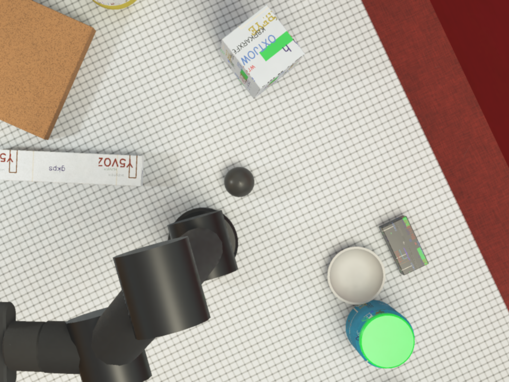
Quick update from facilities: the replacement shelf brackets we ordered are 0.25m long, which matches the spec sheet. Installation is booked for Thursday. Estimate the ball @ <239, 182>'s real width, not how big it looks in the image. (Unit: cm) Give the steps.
Distance from the camera ~ 157.3 cm
Endpoints: (224, 181), (254, 181)
Size in the image = 254 - 224 = 30 px
Focal length ~ 1140 px
Real size = distance from the camera * size in the image / focal length = 157.3 * 30 / 1140 = 4.1 cm
